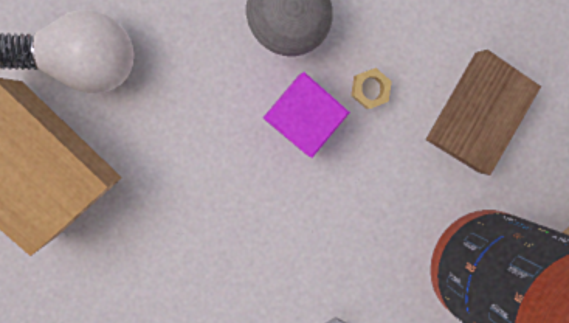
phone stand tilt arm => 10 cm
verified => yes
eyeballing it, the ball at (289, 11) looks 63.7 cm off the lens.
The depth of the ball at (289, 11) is 33.3 cm.
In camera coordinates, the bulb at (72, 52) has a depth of 33.2 cm.
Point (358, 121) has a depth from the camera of 38.2 cm.
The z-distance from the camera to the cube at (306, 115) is 34.9 cm.
